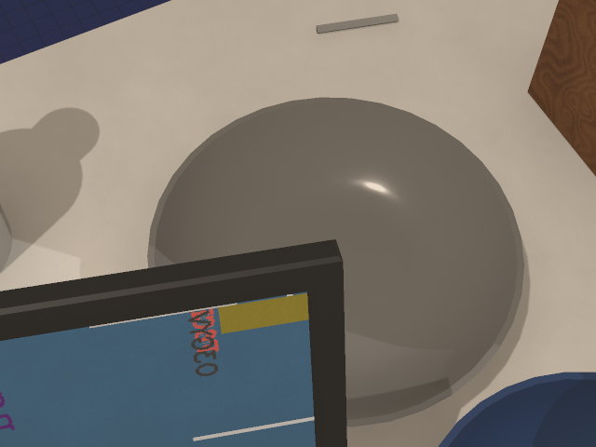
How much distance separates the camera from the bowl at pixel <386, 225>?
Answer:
19.2 in
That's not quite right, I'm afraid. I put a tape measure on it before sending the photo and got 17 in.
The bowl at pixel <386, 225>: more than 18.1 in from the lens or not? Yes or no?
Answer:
no
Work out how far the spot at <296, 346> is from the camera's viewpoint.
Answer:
8.8 in
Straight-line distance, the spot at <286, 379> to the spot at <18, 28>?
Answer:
51.5 in
